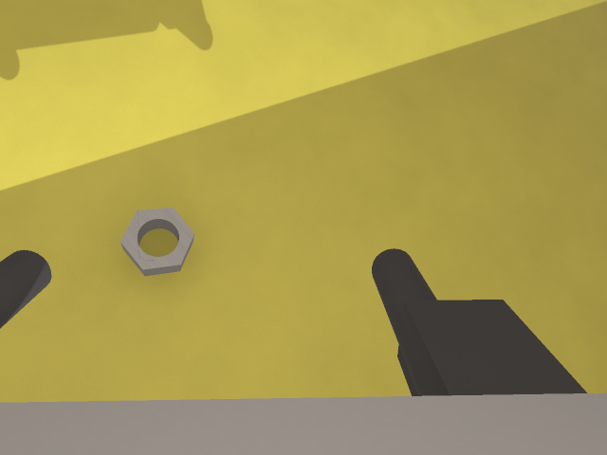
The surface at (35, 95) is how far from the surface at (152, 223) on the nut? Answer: About 10.4 cm.
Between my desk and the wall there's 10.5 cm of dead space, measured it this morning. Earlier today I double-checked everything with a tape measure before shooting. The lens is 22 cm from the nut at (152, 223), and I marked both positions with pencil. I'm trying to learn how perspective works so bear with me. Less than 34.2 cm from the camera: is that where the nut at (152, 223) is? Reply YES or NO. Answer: YES.
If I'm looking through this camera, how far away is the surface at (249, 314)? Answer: About 23.2 cm.
